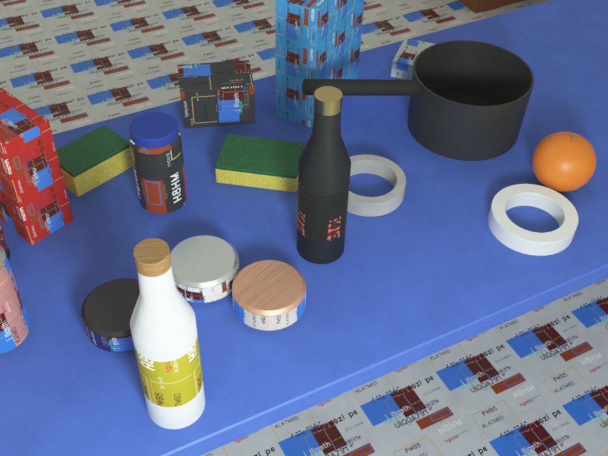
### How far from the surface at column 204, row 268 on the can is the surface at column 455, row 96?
roughly 53.5 cm

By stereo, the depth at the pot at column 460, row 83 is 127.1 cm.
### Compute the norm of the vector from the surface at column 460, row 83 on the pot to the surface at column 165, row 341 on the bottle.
roughly 73.9 cm

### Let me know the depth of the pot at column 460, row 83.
127.1 cm

